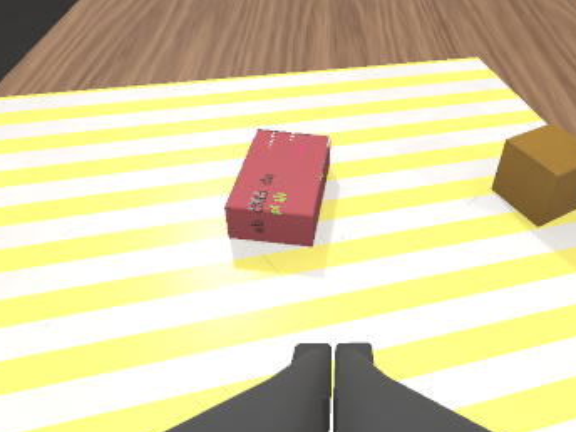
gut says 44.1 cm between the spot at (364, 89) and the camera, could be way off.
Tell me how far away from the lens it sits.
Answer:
About 40.1 cm.
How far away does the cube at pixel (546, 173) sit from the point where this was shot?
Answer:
About 26.4 cm from the camera.
